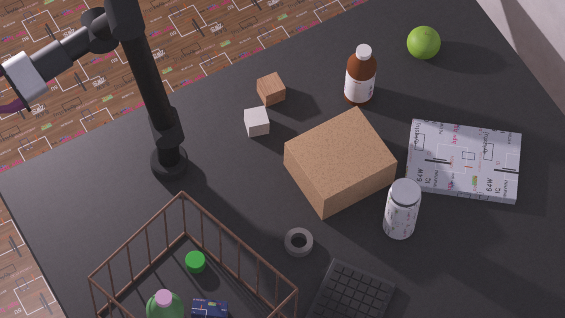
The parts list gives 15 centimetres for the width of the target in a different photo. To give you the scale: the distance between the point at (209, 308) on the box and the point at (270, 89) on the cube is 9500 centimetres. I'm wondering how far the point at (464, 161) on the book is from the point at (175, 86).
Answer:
138 centimetres
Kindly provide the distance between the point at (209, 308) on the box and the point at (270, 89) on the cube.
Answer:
That 9500 centimetres doesn't fit this picture. I'd estimate 49 centimetres.
